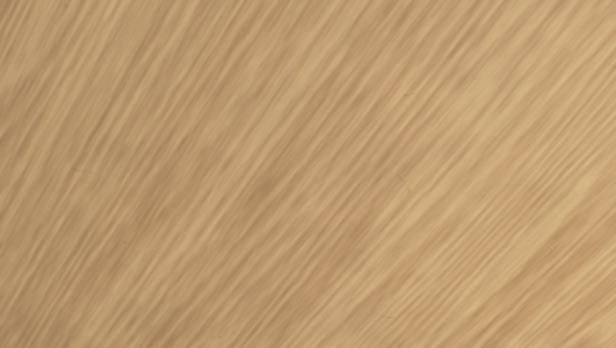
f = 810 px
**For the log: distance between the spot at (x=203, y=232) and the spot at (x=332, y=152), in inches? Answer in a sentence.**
Measured point to point, the spot at (x=203, y=232) and the spot at (x=332, y=152) are 4.8 in apart.

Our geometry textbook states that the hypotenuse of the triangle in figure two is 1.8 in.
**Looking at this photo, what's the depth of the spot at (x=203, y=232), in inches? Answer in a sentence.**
The distance from the camera to the spot at (x=203, y=232) is 24.6 in.

